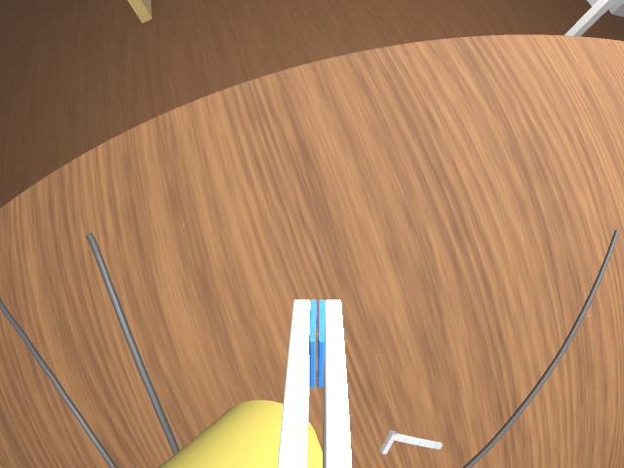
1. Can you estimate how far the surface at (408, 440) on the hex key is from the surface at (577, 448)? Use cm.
16.9
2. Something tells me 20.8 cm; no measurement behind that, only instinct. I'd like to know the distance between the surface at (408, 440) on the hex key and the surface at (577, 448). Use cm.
16.9
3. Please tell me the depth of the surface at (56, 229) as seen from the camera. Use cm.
16.6
